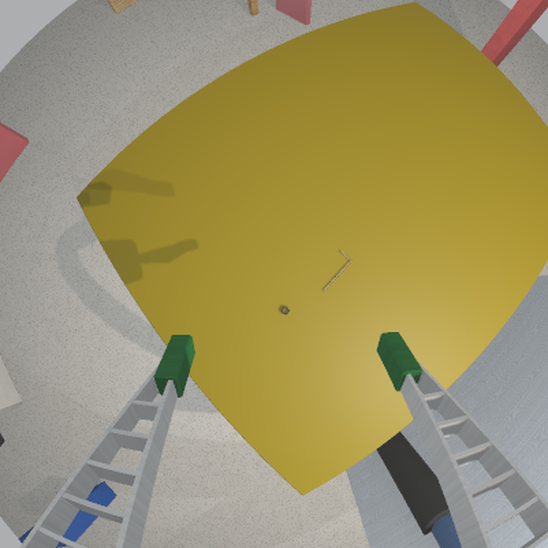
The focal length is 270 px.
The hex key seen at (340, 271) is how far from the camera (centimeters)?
34.8 cm
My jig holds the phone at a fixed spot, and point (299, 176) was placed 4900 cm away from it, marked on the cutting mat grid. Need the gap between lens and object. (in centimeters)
It looks closer to 36.3 cm, so I'd double-check that 4900 cm.
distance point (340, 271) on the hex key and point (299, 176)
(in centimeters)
14.1 cm
